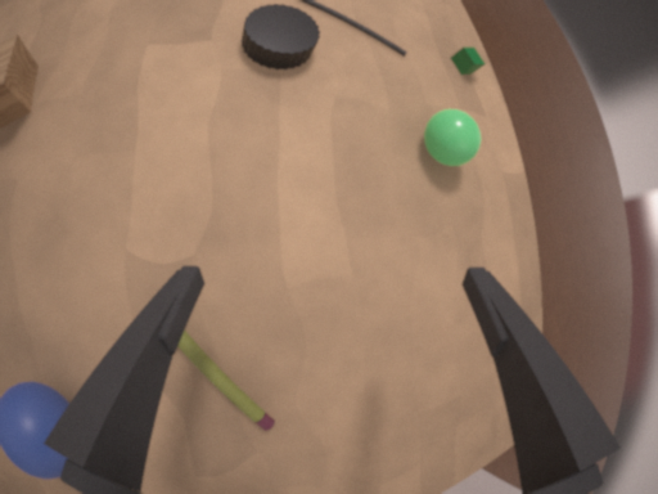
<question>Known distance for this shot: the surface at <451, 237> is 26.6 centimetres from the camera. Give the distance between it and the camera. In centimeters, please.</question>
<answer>26.6 centimetres.</answer>
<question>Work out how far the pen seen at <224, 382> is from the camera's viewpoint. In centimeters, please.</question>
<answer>17.5 centimetres.</answer>
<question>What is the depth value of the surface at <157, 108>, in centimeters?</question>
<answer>18.5 centimetres.</answer>
